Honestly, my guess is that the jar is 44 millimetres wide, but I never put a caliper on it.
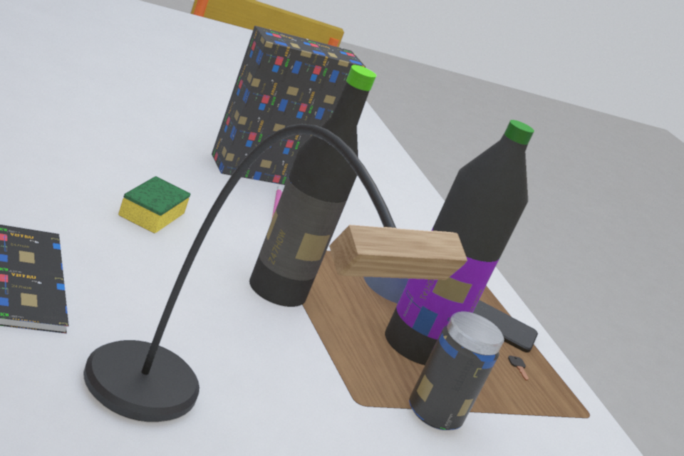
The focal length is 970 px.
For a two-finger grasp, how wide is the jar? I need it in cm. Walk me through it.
Distance ~ 105.8 cm
Endpoints: (429, 357), (483, 385)
Size in pixels = sqrt((483 - 429)**2 + (385 - 357)**2) = 61 px
Real size = distance * size in pixels / focal length = 105.8 * 61 / 970 = 6.7 cm
